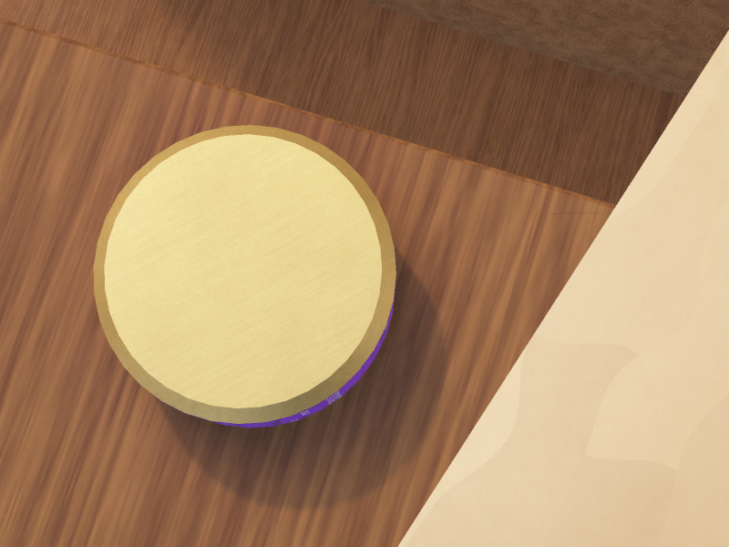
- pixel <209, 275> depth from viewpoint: 31.3 centimetres
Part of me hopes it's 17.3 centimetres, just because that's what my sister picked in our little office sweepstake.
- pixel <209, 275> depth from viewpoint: 31.3 centimetres
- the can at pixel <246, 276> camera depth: 31.2 centimetres
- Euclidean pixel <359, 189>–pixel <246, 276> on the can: 4 centimetres
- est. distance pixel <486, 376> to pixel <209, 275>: 9 centimetres
